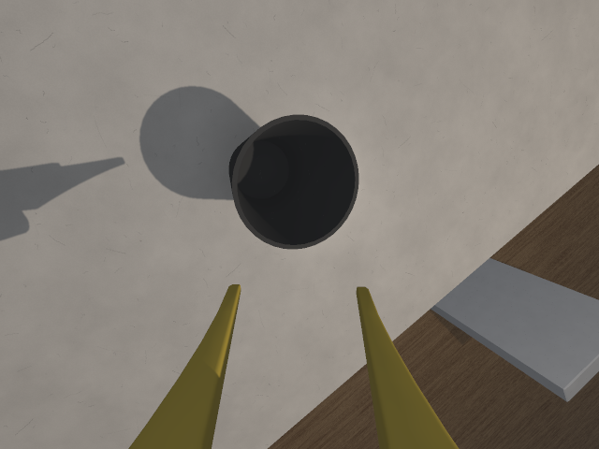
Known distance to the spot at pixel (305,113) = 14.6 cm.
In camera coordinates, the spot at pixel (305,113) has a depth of 14.6 cm.
